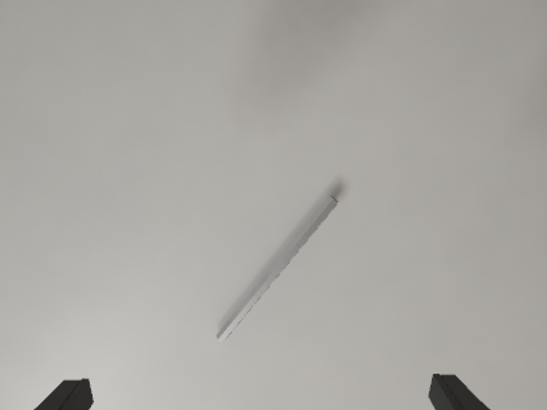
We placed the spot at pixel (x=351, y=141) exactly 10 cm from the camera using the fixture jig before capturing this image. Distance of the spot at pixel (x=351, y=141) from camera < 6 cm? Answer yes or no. no
